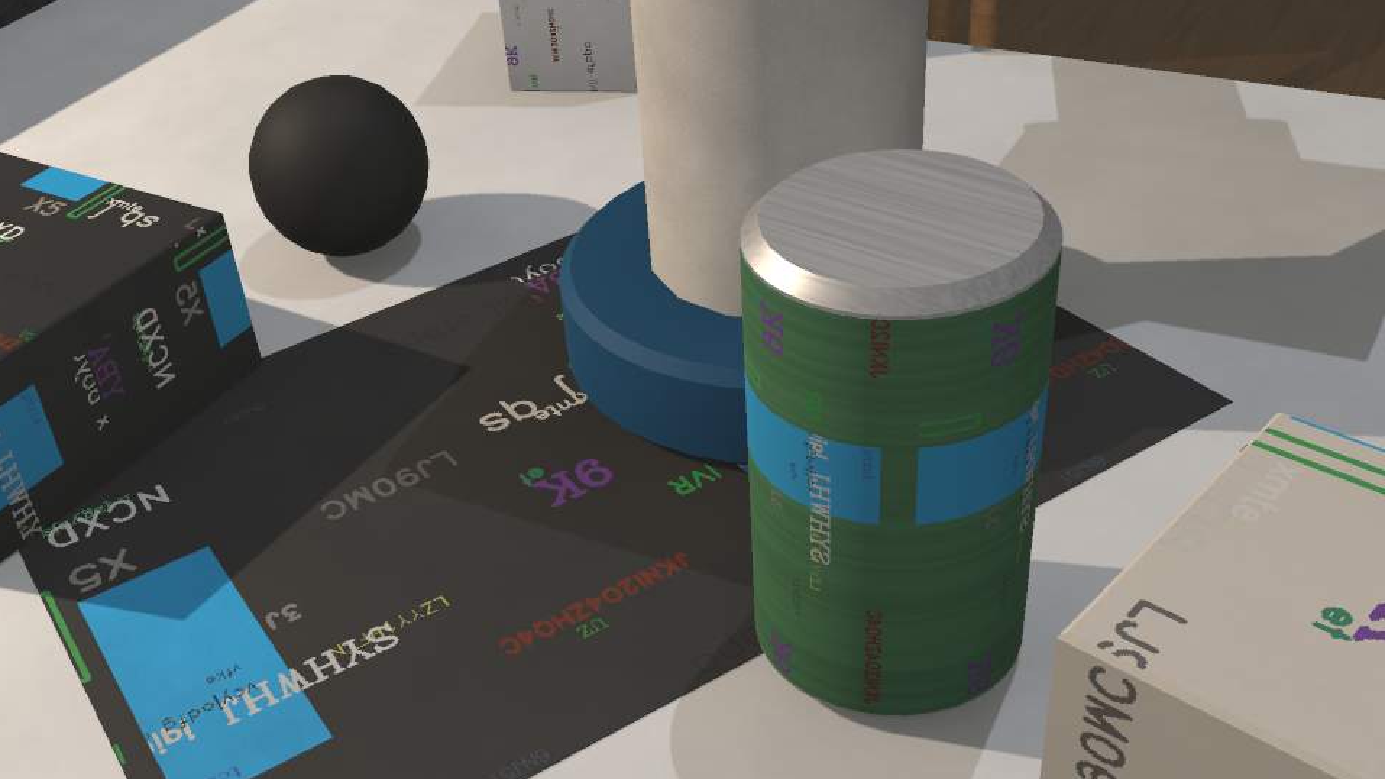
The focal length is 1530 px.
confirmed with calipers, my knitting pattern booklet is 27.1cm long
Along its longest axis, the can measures 13.2cm.
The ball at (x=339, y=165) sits 53.8cm from the camera.
